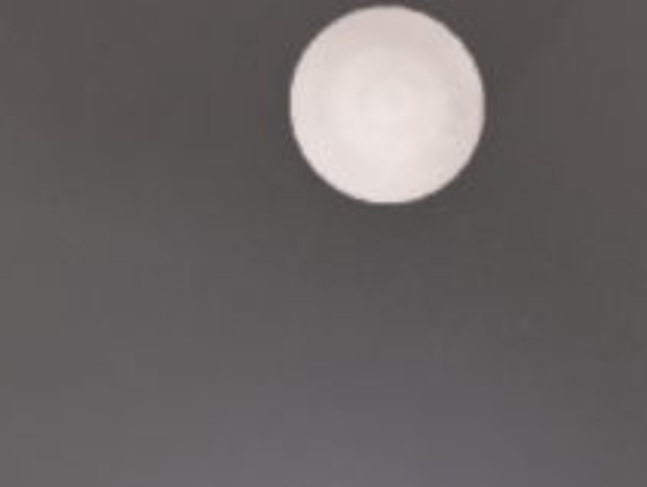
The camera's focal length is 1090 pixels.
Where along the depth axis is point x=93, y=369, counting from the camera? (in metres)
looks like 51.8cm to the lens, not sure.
roughly 0.254 meters
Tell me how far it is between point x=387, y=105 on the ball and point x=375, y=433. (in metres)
roughly 0.084 meters
